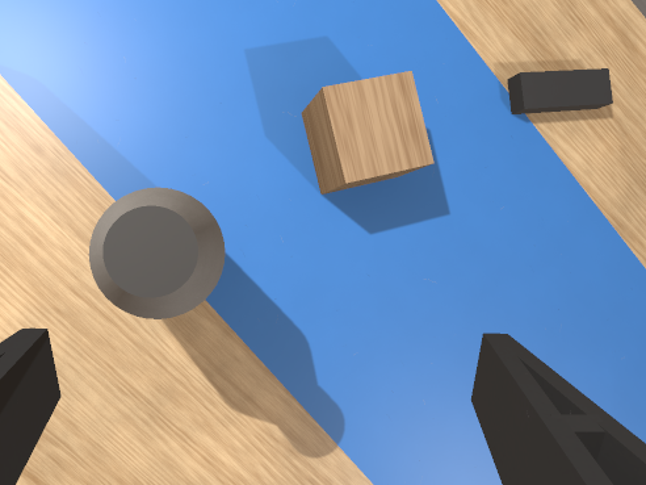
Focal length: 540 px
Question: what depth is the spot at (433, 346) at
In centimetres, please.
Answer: 39 cm

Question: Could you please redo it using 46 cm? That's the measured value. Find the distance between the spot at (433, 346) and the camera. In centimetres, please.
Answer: 46 cm

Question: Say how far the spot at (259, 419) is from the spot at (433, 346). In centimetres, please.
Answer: 16 cm

